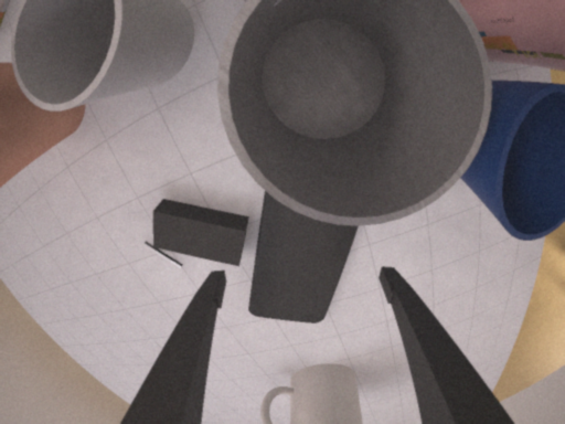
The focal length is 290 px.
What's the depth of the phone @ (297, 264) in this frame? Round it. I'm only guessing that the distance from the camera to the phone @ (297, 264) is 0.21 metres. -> The phone @ (297, 264) has a depth from the camera of 0.22 metres.
